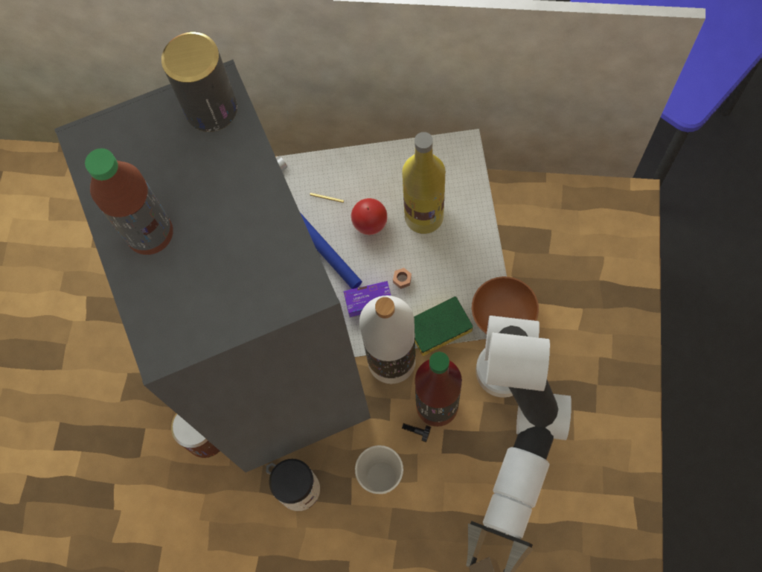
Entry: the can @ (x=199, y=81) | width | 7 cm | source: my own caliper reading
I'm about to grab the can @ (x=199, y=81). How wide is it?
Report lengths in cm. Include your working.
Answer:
True size = 7.0 cm, as given
Answer: 7.0 cm
